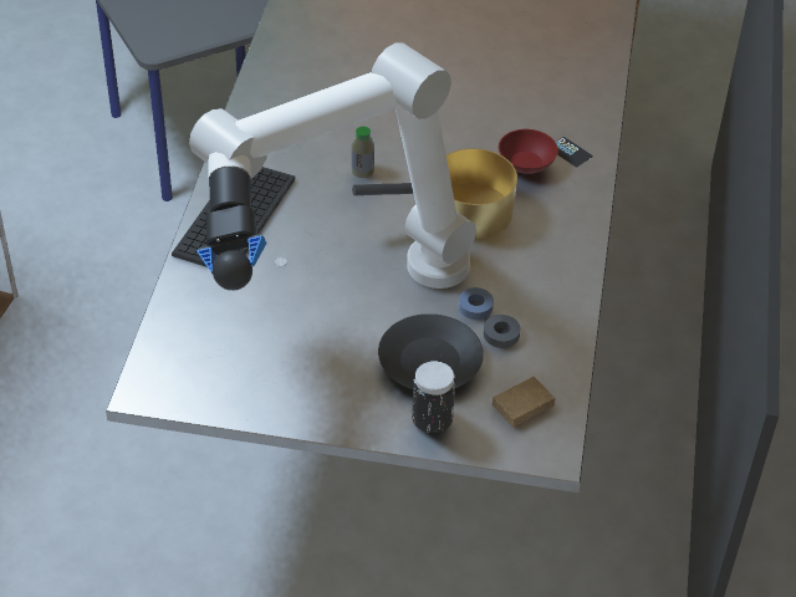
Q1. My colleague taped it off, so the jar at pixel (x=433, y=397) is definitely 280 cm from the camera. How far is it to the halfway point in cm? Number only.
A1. 140

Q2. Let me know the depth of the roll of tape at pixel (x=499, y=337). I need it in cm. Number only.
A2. 302

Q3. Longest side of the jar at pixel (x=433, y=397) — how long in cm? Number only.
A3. 13

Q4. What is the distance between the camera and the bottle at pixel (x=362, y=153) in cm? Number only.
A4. 330

